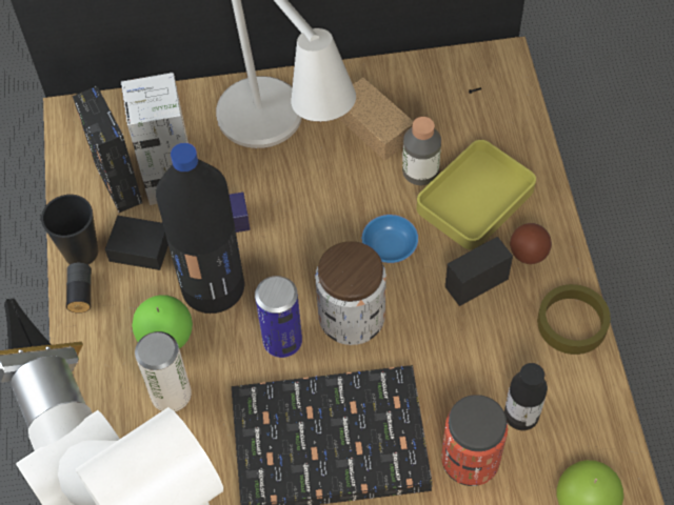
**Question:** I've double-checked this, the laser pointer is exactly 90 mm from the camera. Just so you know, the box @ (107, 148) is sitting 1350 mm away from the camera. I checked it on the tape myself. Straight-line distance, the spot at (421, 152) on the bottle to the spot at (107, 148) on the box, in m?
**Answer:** 0.36

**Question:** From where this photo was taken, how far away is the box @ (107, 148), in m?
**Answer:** 1.35

